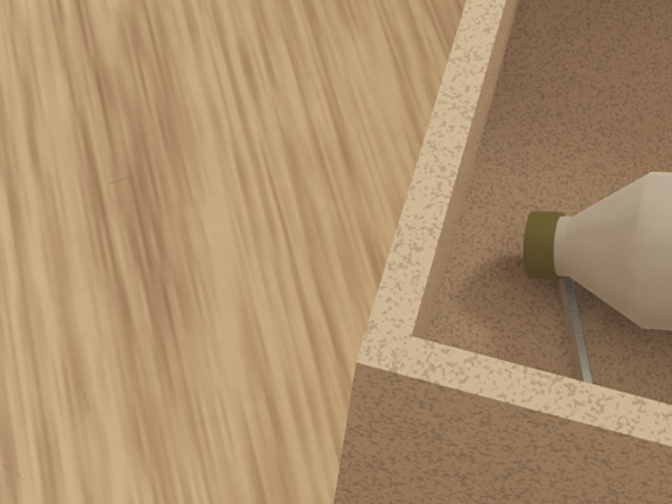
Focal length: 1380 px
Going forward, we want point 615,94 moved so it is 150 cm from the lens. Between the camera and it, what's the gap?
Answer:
67.9 cm
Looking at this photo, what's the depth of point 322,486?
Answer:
55.3 cm
